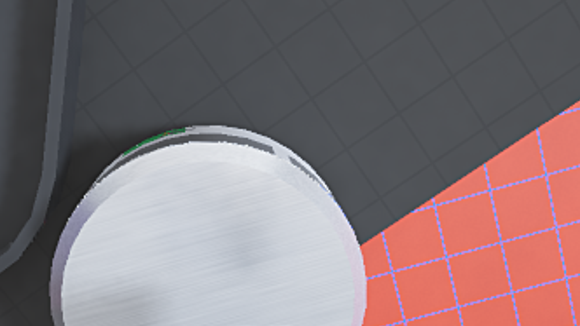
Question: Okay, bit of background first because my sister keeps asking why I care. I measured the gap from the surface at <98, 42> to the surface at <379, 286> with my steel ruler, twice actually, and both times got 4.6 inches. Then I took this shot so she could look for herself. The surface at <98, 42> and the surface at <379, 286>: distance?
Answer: 4.6 inches

